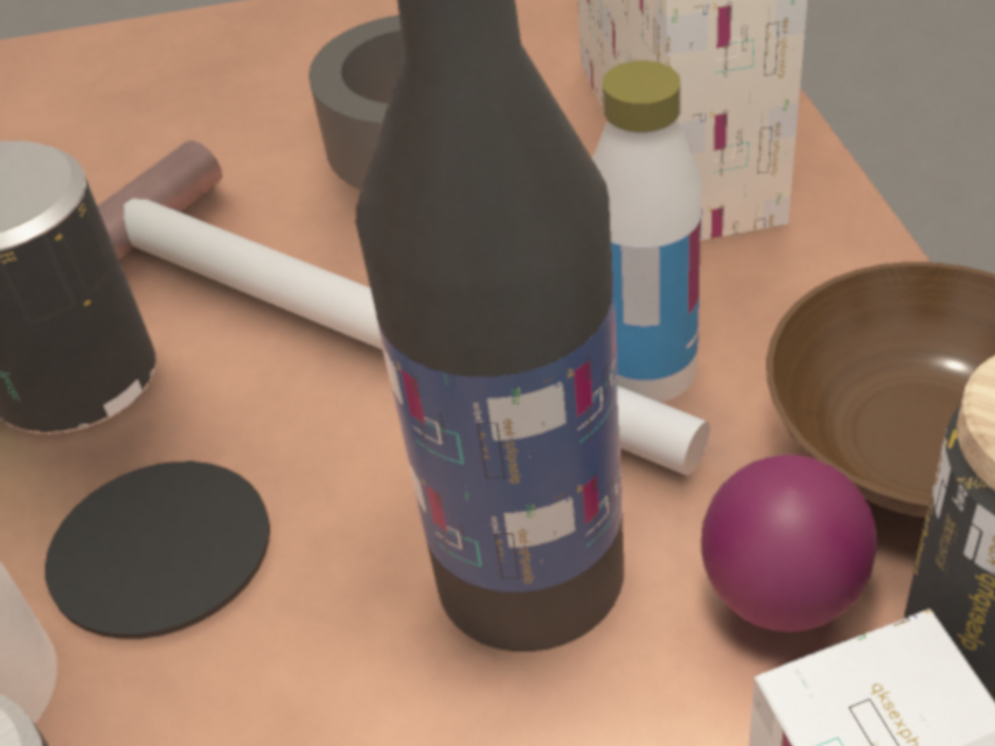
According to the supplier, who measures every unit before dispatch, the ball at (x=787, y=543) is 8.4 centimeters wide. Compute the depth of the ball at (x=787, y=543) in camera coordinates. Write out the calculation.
Real size = 8.4 cm, as given
Endpoints: (709, 503), (867, 582)
Size in the image = √((867 - 709)² + (582 - 503)²) = 177 px
Focal length ≈ 1280 px
Distance = focal length · real size / size in the image = 1280 · 8.4 / 177 = 60.7 cm
